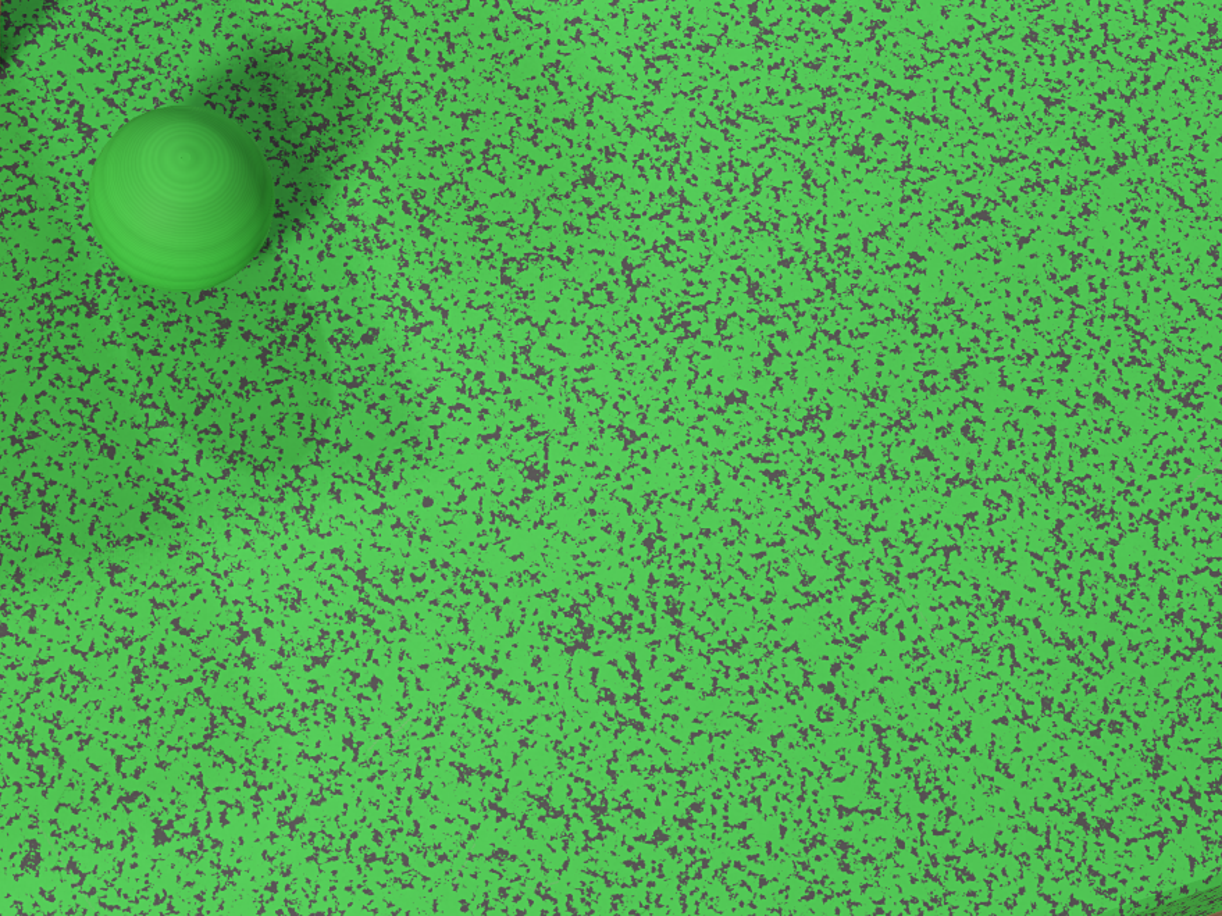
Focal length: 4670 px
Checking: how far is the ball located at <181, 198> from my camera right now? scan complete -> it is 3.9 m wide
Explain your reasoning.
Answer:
3.9 m can't be right, so I'll go by the picture.
Actual size ~ 3.9 cm
Edge pixels: (89, 198), (274, 198)
Size in pixels = 274 - 89 = 185 px
Depth = focal length * actual size / size in pixels = 4670 * 3.9 / 185 = 98.4 cm
